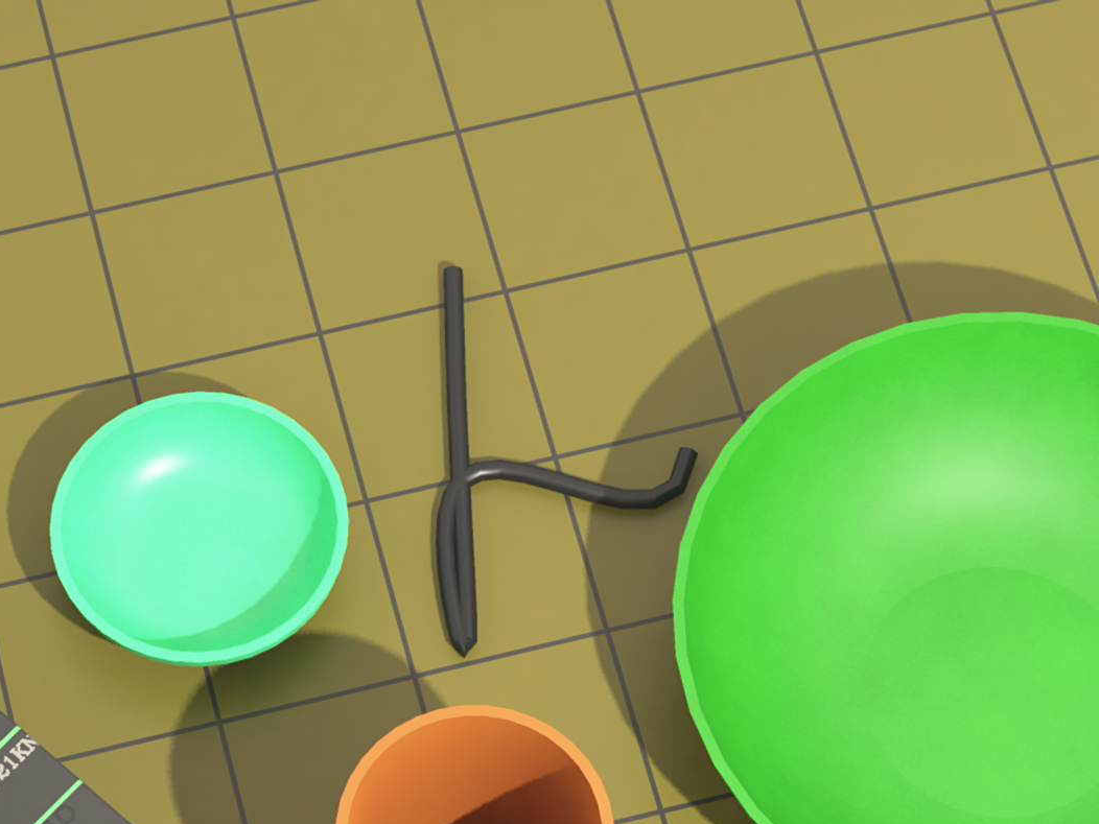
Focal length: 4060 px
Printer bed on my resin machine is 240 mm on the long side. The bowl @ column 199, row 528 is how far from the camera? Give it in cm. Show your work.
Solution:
True span: about 8.6 cm
Opposite edges: (50, 528), (347, 528)
Apparent span = 347 - 50 = 297 px
Distance = focal length * true span / apparent span = 4060 * 8.6 / 297 = 117.6 cm
